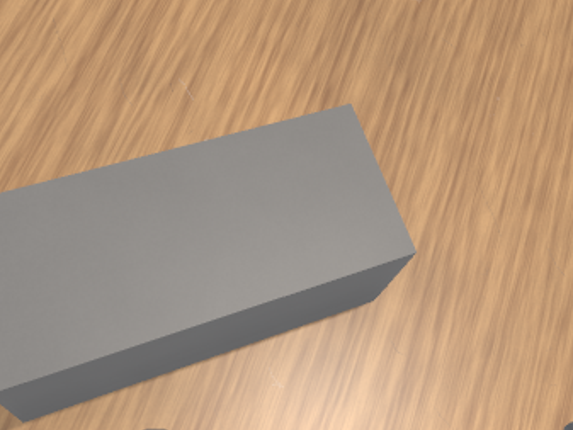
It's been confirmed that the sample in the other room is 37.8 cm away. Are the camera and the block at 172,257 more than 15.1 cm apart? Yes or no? Yes
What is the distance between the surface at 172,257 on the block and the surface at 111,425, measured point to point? Approximately 5.9 cm.
